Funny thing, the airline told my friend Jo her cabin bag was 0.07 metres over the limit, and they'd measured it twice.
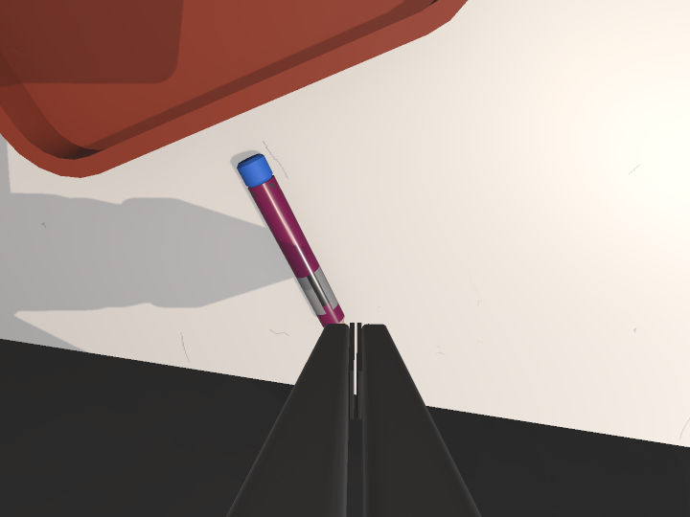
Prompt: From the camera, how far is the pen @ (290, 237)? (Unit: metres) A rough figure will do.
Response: 0.14 metres

